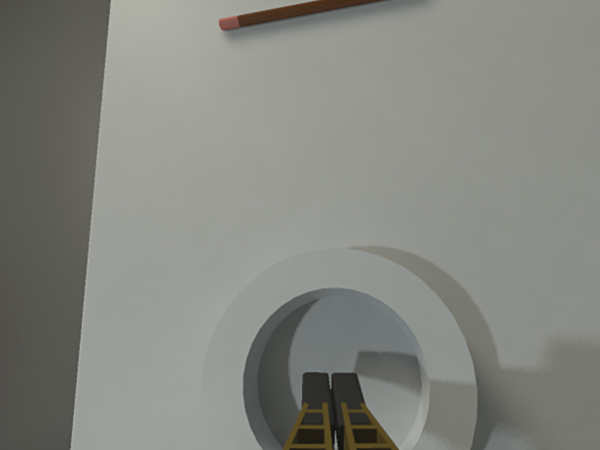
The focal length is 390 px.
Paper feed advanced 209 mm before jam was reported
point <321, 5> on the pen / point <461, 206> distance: 157 mm
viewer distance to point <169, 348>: 199 mm
